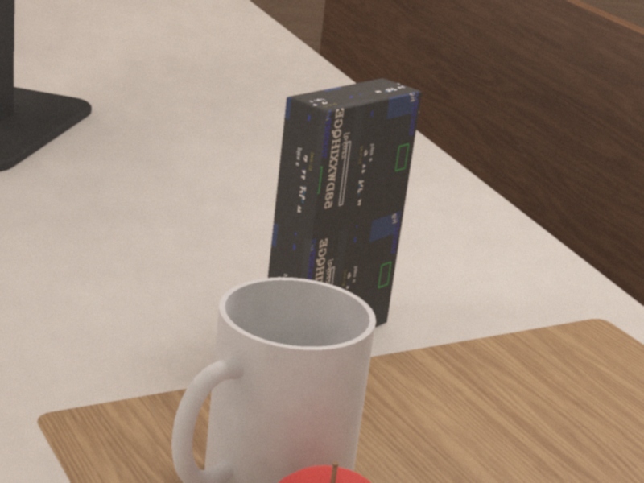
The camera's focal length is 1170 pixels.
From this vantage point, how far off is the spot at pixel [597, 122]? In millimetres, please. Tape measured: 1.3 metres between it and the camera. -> 1300 mm
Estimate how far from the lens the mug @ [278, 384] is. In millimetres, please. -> 545 mm
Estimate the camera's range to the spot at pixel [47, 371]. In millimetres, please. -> 690 mm
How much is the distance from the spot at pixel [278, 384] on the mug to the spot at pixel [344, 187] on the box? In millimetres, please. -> 194 mm
